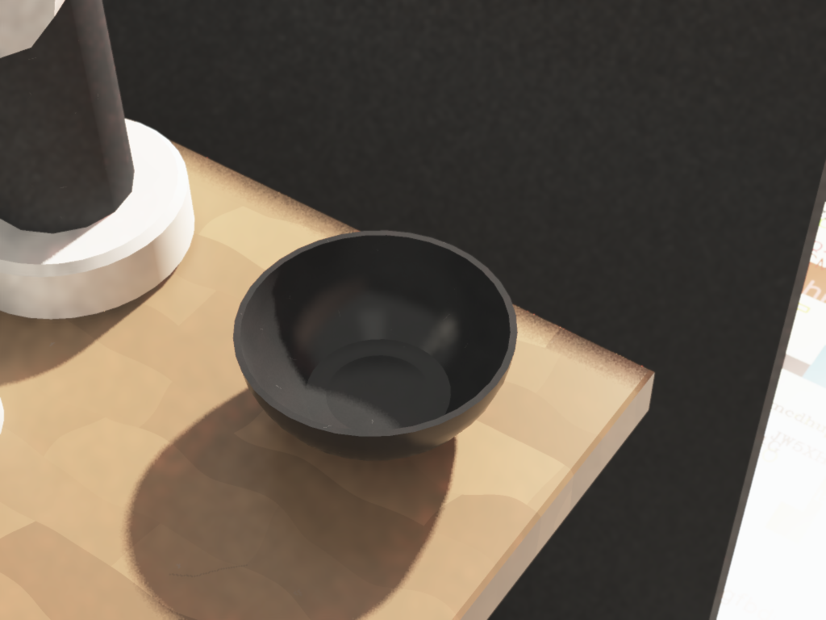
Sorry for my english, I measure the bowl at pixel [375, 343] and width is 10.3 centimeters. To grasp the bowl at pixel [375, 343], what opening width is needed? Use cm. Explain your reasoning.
Physical span: about 10.3 cm (given)
Answer: 10.3 cm
